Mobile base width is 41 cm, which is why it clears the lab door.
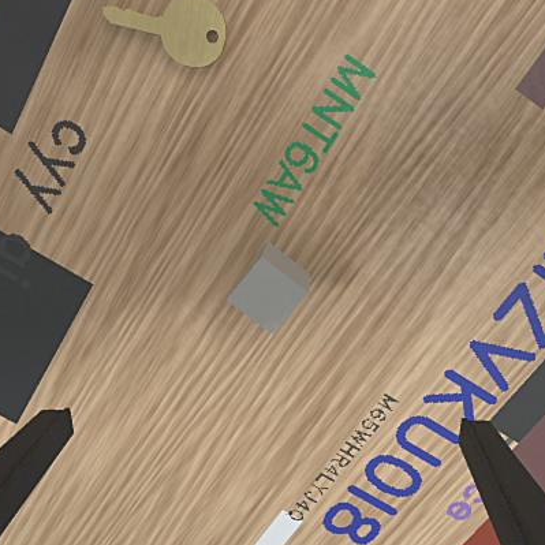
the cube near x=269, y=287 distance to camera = 17 cm.
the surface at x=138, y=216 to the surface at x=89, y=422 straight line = 9 cm.
